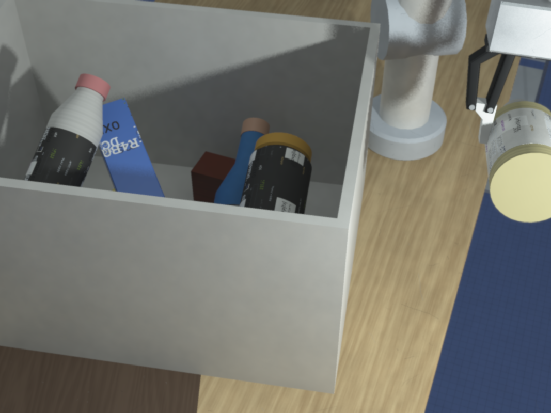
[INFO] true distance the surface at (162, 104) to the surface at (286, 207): 26 cm
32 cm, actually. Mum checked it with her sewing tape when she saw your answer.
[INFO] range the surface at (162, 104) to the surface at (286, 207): 32 cm
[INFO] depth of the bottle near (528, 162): 75 cm
